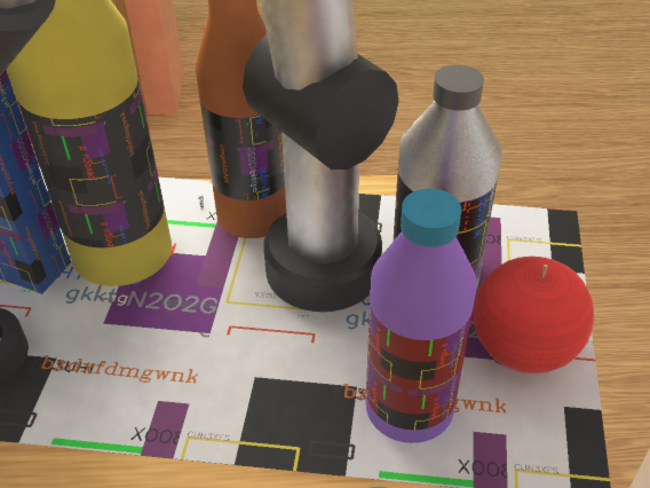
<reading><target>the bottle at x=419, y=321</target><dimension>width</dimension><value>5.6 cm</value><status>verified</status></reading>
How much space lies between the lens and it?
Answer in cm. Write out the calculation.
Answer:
True size = 5.6 cm, as given
Edge pixels: (370, 313), (471, 318)
Size in the image = √((471 - 370)² + (318 - 313)²) = 101 px
Focal length ≈ 820 px
Depth = focal length × true size / size in the image = 820 × 5.6 / 101 = 45.5 cm
